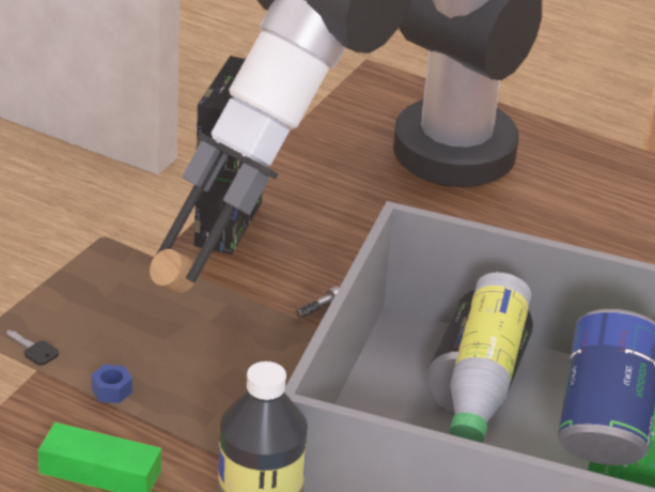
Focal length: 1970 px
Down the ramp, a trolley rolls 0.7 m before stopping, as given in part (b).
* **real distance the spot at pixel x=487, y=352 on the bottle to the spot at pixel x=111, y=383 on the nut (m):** 0.35
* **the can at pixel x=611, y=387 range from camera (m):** 1.58
